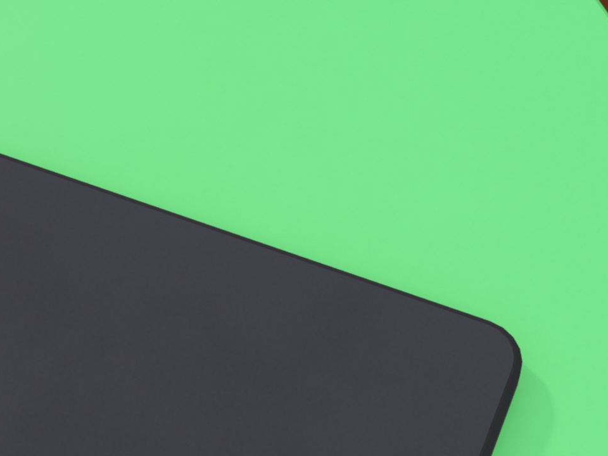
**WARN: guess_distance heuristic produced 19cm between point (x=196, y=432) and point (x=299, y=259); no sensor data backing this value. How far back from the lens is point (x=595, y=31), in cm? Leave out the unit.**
39.2

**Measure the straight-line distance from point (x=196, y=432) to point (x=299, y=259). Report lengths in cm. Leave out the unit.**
4.7

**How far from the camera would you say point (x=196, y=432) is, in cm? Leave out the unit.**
32.2

